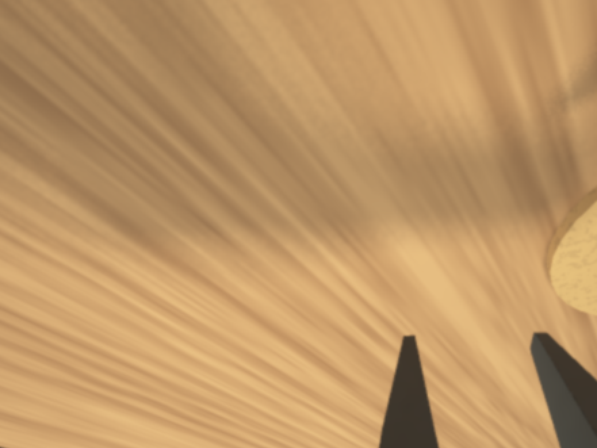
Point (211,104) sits 0.116 m from the camera.
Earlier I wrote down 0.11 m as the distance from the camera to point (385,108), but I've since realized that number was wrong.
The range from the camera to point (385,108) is 0.116 m.
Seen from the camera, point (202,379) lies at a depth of 0.222 m.
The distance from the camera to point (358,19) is 0.1 m.
